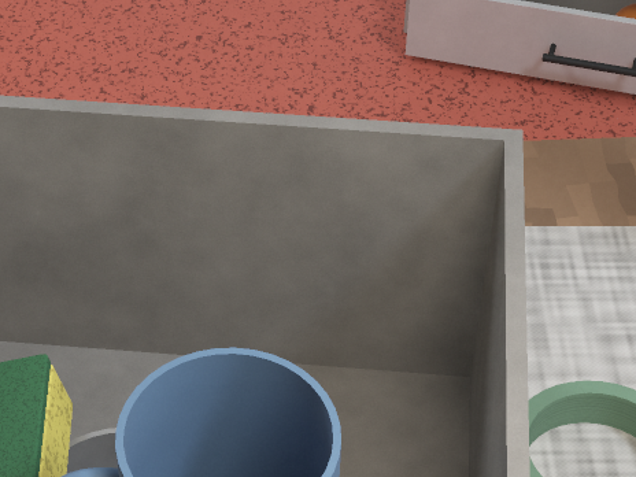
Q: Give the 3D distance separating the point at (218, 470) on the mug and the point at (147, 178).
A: 7.9 inches
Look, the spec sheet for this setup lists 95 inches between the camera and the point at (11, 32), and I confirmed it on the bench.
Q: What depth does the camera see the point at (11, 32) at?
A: 95 inches
